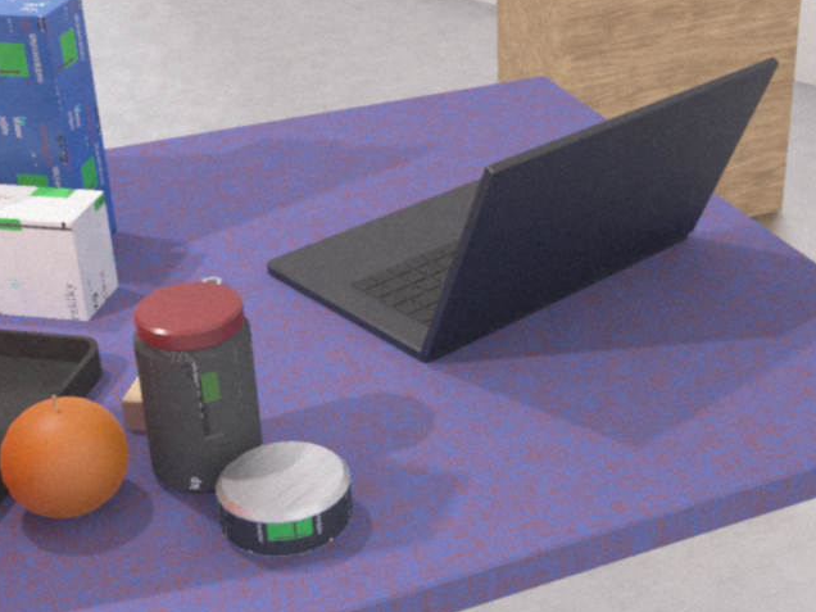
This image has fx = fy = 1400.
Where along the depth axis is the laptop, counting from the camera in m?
1.033 metres
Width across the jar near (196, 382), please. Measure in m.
0.073 metres
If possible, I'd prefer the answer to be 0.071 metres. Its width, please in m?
0.073 metres
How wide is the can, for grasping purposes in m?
0.082 metres
